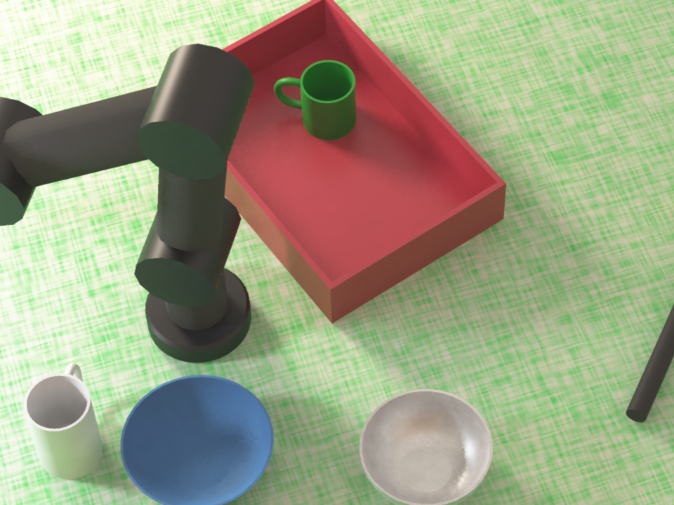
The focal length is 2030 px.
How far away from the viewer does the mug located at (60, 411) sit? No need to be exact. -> 8 ft
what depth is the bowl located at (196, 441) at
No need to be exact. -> 8 ft
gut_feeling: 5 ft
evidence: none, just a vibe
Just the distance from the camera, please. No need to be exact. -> 8 ft
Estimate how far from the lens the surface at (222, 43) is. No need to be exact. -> 9 ft
